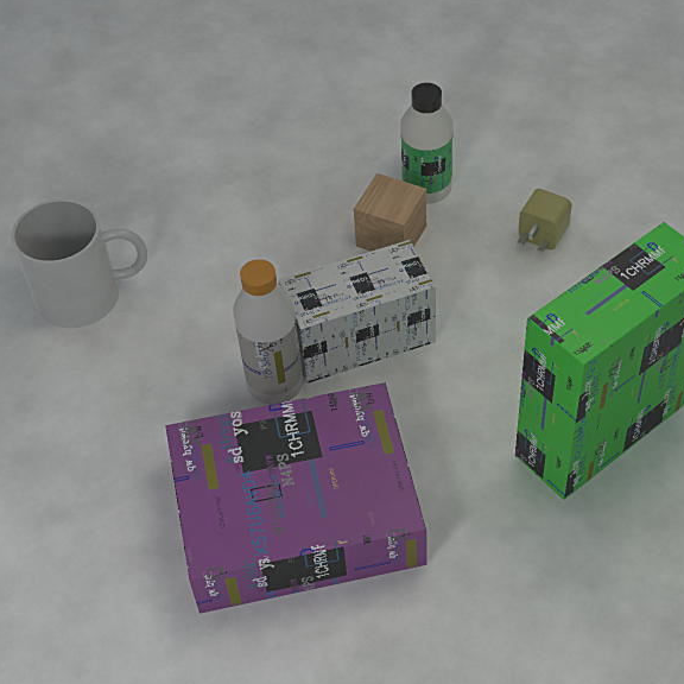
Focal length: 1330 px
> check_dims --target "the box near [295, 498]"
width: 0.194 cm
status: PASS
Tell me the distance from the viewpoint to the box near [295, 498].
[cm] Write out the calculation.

0.194 cm can't be right, so I'll go by the picture.
Real span ≈ 19.4 cm
Opposite edges: (179, 520), (410, 473)
Span in the image = √((410 − 179)² + (520 − 473)²) = 236 px
Depth = focal length × real span ÷ span in the image = 1330 × 19.4 ÷ 236 = 109.3 cm
